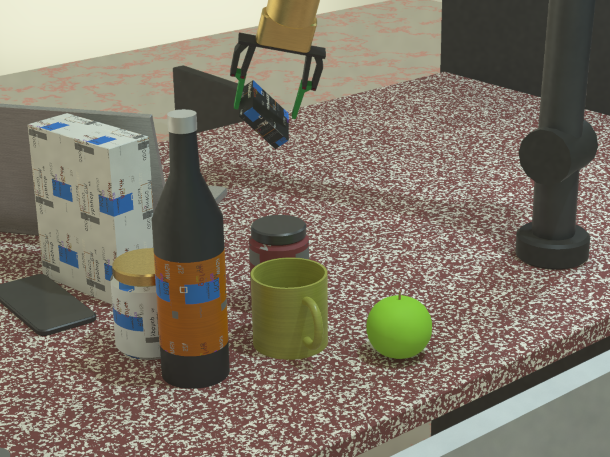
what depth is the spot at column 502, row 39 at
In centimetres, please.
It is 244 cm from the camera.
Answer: The spot at column 502, row 39 has a depth from the camera of 244 cm.
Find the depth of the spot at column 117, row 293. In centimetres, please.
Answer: The z-distance from the camera to the spot at column 117, row 293 is 141 cm.
